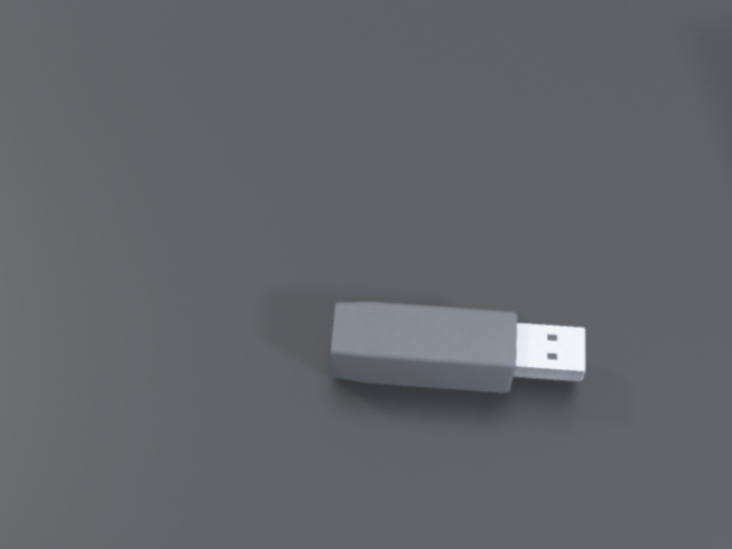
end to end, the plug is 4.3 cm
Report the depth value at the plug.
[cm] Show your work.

True span = 4.3 cm (from the question)
Edge pixels: (331, 339), (585, 357)
Apparent span = sqrt((585 - 331)^2 + (357 - 339)^2) = 255 px
Focal length: about 1350 px
Distance = focal length * true span / apparent span = 1350 * 4.3 / 255 = 22.8 cm
